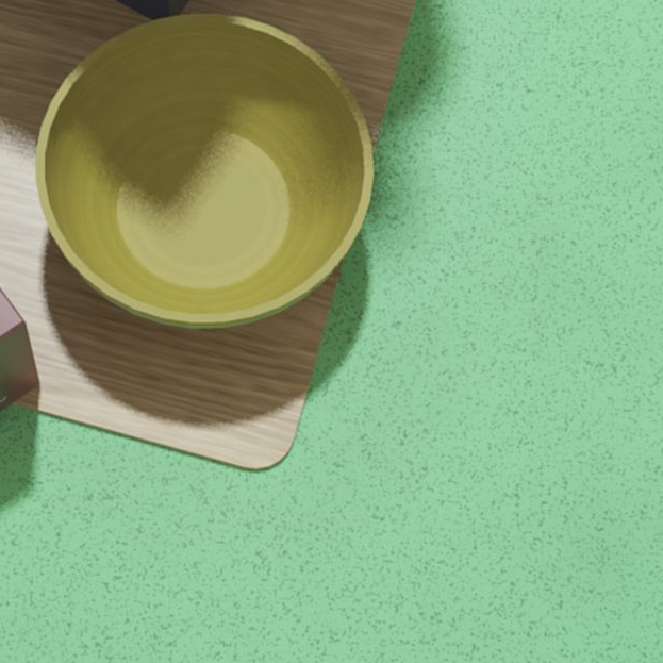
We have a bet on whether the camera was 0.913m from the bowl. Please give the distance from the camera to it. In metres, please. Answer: 0.696m
